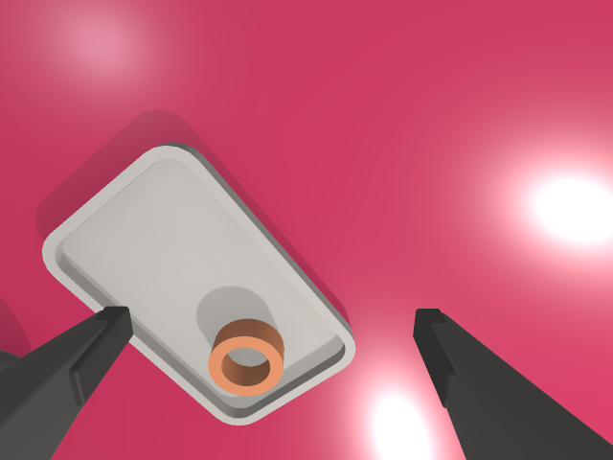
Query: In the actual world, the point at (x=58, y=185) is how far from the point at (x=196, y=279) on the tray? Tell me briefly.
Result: ~9.7 centimetres
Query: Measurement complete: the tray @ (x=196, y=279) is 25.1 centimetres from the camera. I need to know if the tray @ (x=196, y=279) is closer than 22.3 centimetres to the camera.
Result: No.
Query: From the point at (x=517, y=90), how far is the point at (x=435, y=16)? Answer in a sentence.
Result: I get 6.1 centimetres.
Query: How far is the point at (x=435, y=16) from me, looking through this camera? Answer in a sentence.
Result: The camera is 20 centimetres from the point at (x=435, y=16).
